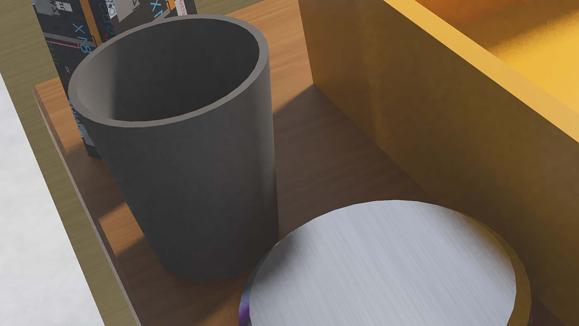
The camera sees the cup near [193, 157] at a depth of 12 inches.
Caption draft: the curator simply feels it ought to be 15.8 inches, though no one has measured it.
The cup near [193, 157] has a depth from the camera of 12 inches.
